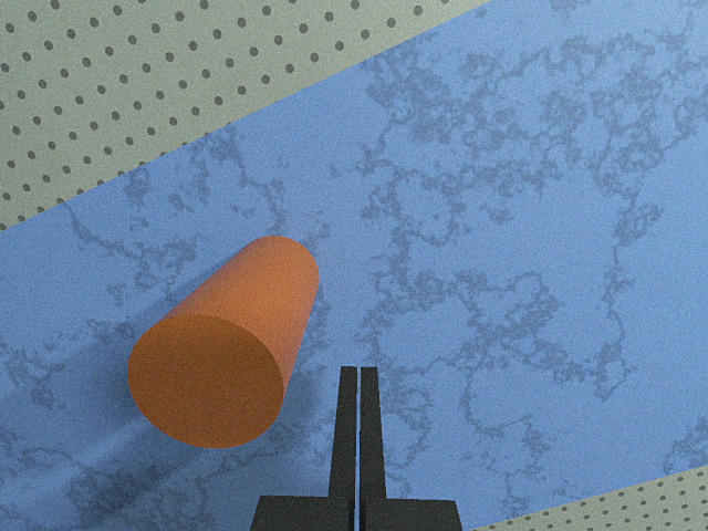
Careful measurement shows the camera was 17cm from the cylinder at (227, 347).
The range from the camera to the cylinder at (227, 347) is 17cm.
